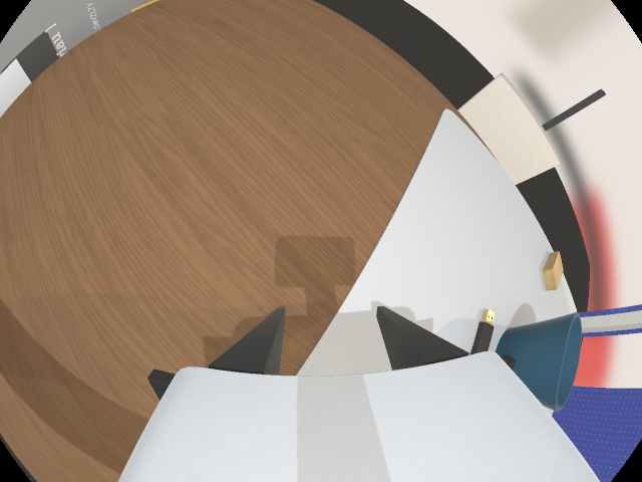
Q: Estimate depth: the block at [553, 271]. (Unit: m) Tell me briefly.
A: I'd estimate 0.201 m.
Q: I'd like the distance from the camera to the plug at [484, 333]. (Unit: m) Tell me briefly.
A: The depth is 0.148 m.
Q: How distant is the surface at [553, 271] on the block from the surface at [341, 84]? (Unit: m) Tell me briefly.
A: ~0.341 m
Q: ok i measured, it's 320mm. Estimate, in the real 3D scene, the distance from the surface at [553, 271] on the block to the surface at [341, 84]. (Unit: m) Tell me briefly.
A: I get 0.32 m.
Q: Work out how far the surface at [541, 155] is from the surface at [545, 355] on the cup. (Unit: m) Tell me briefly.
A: I get 1.704 m.
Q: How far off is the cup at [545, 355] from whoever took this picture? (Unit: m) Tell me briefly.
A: 0.098 m from the camera.
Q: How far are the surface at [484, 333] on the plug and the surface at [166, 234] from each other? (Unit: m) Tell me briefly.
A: Straight line: 0.22 m.
